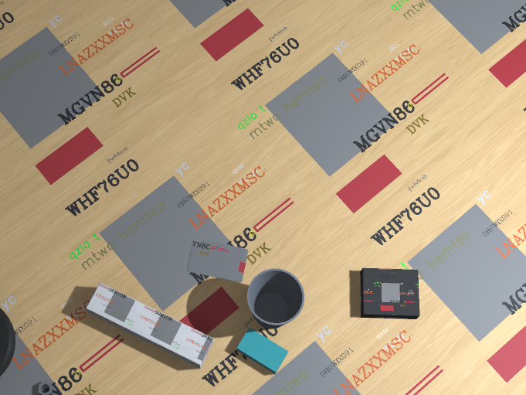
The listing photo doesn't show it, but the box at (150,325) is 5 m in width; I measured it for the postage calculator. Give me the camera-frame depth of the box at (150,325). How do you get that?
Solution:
5 m can't be right, so I'll go by the picture.
True size ~ 4.7 cm
Edge pixels: (142, 339), (156, 310)
Size in pixels = sqrt((156 - 142)**2 + (339 - 310)**2) = 32 px
Focal length ~ 1000 px
Depth = focal length * true size / size in pixels = 1000 * 4.7 / 32 = 146.9 cm
